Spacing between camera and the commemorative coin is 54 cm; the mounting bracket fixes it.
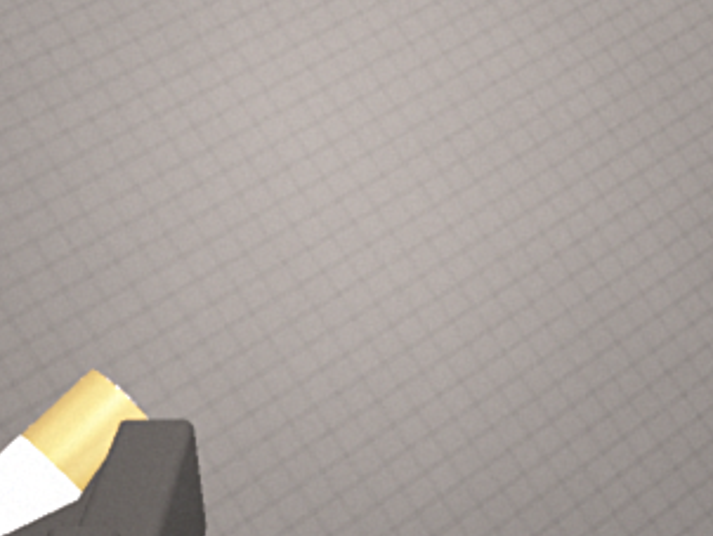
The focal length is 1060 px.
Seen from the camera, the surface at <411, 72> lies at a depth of 35.1 cm.
